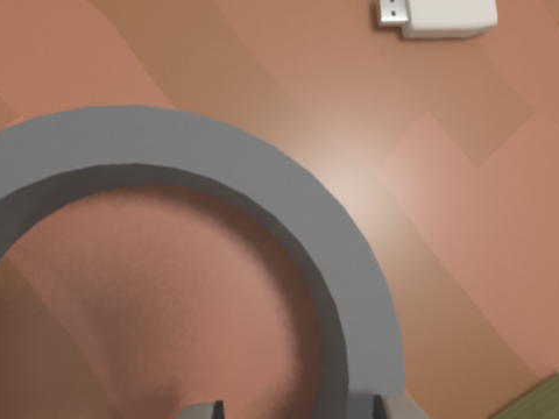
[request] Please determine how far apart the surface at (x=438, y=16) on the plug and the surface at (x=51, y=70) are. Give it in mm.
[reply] 91
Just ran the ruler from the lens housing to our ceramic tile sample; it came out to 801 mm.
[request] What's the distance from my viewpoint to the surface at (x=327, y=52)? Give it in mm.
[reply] 113
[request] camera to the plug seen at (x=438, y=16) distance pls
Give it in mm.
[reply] 111
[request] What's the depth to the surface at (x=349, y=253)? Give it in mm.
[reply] 84
